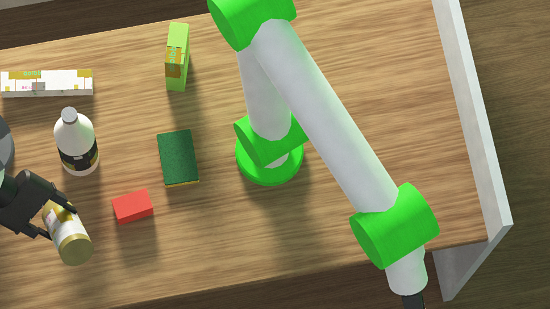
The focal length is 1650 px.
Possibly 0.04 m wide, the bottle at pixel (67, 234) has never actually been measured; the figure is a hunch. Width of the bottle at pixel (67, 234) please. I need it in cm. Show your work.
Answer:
Distance ~ 287.3 cm
Edges: (51, 238), (81, 223)
Apparent size = sqrt((81 - 51)**2 + (238 - 223)**2) = 34 px
True size = distance * apparent size / focal length = 287.3 * 34 / 1650 = 5.9 cm
